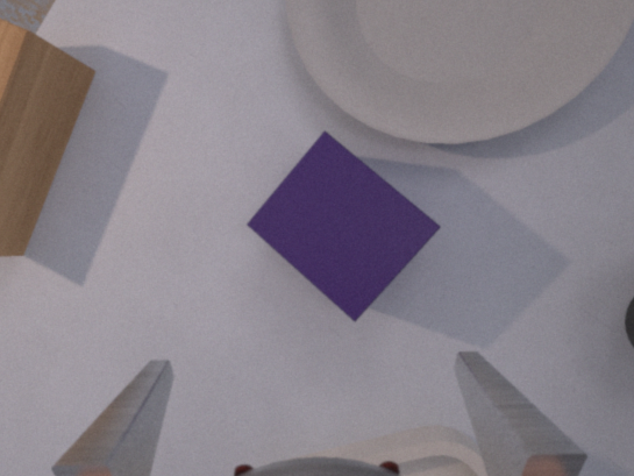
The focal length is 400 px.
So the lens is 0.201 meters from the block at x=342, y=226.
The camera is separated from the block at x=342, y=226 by 0.201 meters.
